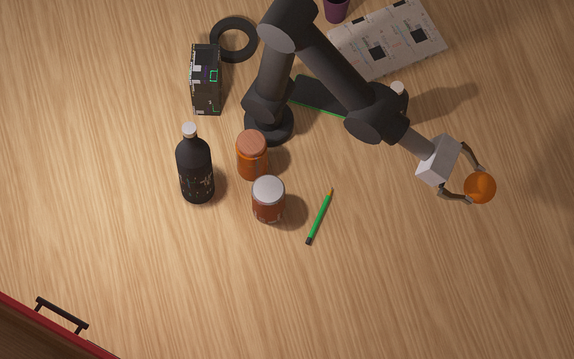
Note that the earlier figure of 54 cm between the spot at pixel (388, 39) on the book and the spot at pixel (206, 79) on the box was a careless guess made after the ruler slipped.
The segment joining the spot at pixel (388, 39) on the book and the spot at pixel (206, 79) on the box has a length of 49 cm.
